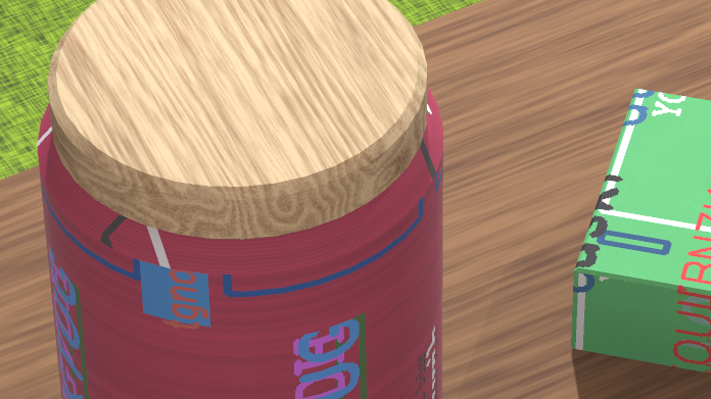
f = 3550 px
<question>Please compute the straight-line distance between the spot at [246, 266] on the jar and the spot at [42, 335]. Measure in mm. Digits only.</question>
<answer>148</answer>
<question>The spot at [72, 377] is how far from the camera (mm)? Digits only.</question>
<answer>803</answer>
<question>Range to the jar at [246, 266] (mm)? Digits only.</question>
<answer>749</answer>
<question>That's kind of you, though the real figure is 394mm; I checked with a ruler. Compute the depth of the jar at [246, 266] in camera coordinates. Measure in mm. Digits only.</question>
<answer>394</answer>
